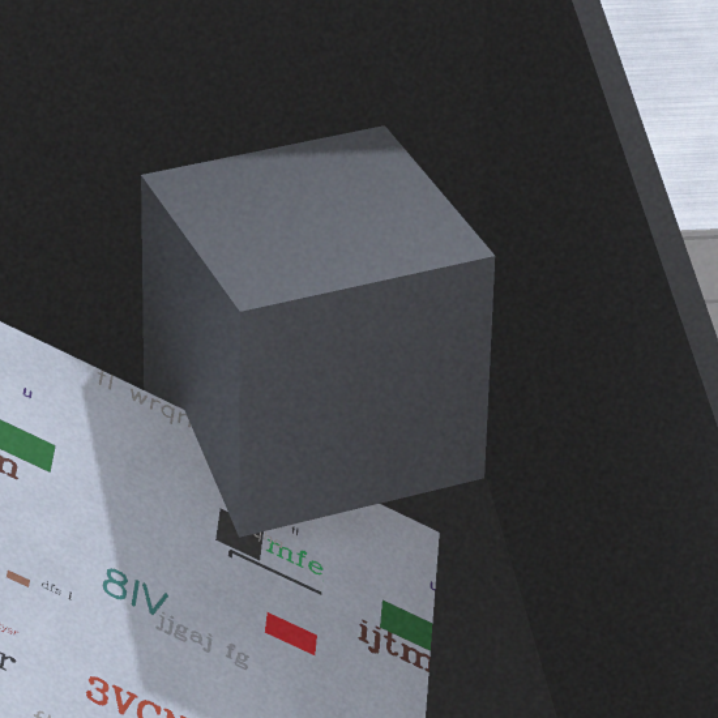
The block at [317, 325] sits 24.6 inches from the camera.
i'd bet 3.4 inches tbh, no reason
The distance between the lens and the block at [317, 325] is 24.6 inches.
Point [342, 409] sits 25 inches from the camera.
